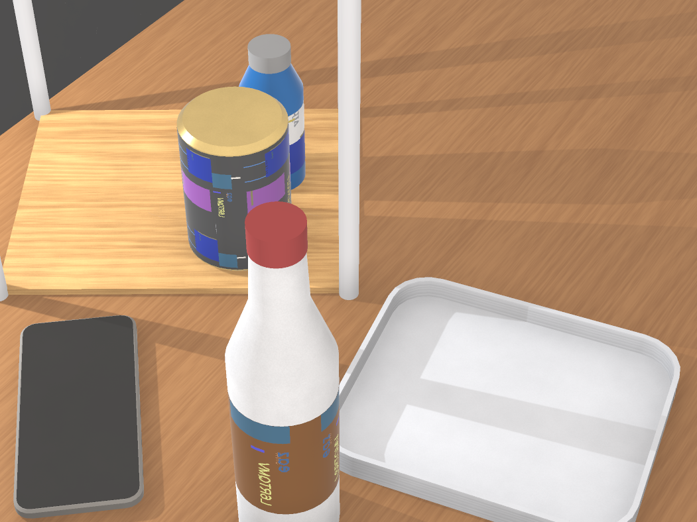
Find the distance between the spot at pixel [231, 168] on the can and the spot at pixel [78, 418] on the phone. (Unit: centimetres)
18.7 centimeters.

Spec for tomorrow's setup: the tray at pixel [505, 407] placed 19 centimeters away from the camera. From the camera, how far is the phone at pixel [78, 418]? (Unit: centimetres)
87.8 centimeters.

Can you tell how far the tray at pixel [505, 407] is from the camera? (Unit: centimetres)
89.3 centimeters.

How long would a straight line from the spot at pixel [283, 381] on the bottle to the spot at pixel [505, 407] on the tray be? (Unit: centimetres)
22.3 centimeters.

